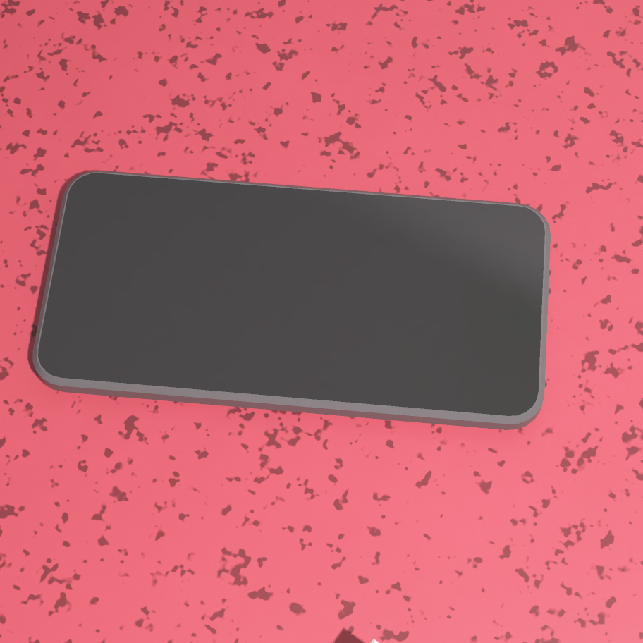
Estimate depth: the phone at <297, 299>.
Roughly 457 mm.
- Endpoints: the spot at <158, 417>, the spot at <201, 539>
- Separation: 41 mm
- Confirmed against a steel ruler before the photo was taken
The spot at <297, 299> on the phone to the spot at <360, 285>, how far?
Roughly 20 mm.
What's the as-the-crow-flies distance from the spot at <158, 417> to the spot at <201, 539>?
41 mm.
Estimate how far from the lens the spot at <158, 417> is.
Roughly 454 mm.
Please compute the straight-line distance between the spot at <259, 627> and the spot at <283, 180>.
Roughly 146 mm.
